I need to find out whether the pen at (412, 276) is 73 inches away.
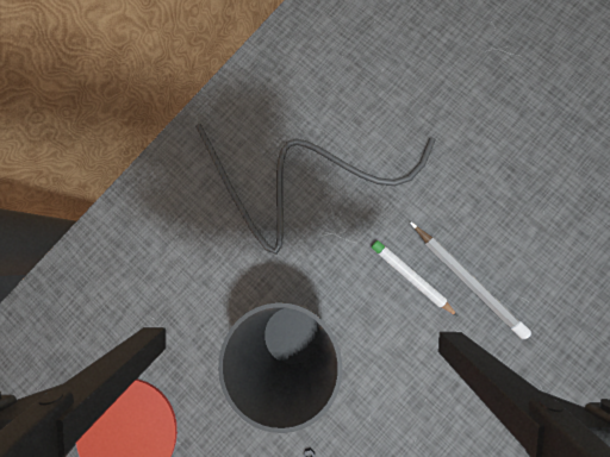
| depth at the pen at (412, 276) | 11.3 inches |
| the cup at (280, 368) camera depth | 11 inches |
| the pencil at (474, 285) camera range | 11.2 inches |
